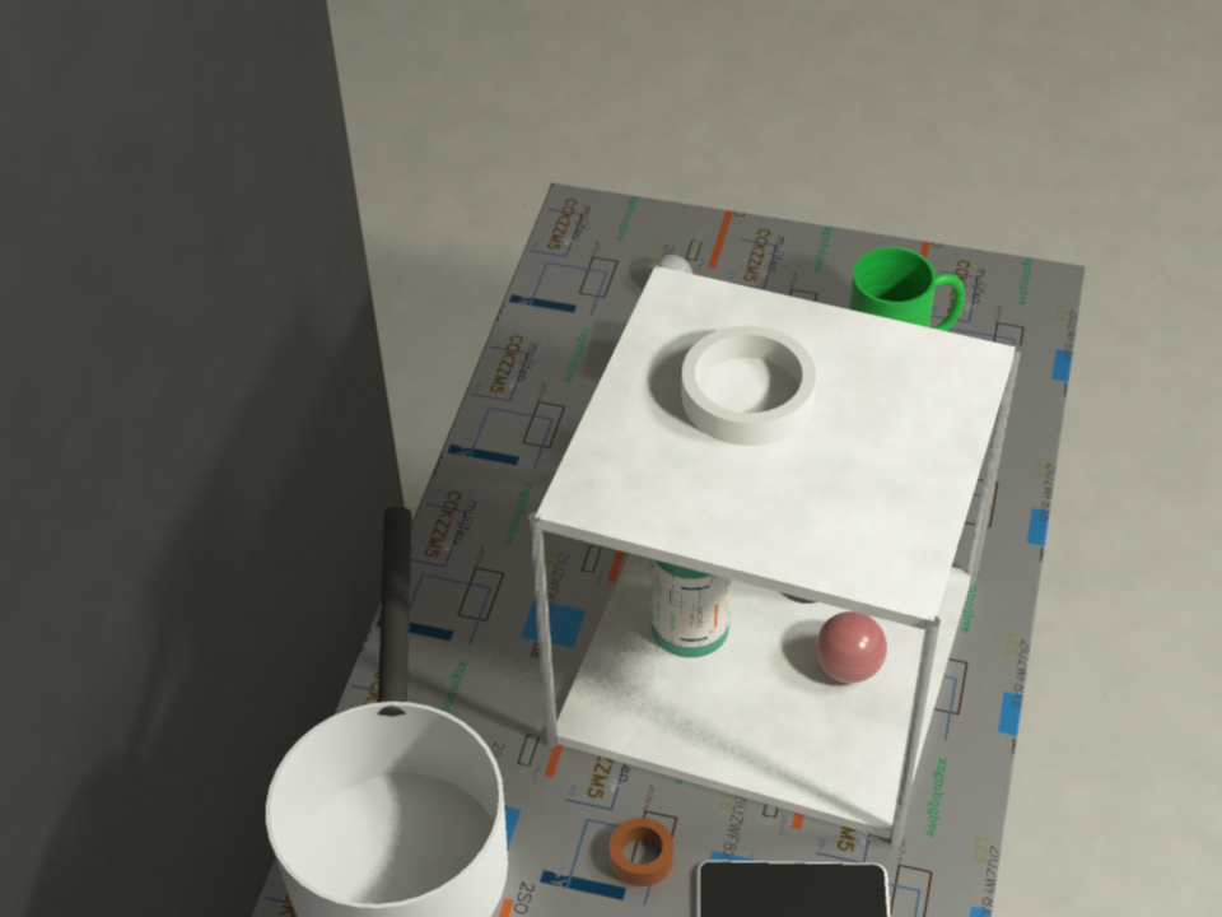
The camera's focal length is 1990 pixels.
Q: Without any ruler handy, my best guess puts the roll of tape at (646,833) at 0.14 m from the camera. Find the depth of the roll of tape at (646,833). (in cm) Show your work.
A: Physical span ~ 4.6 cm
Edge pixels: (610, 852), (672, 852)
Span in the image = 672 - 610 = 62 px
Distance from the camera = focal length * physical span / span in the image = 1990 * 4.6 / 62 = 147.6 cm
